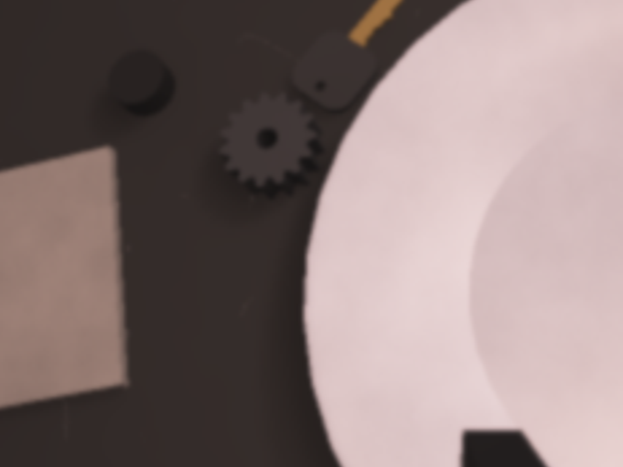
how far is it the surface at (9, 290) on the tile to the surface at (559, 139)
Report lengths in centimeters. about 19.6cm
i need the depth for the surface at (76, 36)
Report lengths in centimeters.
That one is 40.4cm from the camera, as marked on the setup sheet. 40.4cm
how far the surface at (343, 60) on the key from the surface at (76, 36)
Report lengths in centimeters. about 11.1cm
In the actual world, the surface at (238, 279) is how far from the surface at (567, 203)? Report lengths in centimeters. about 11.1cm
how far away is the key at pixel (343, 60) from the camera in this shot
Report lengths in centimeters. about 36.6cm
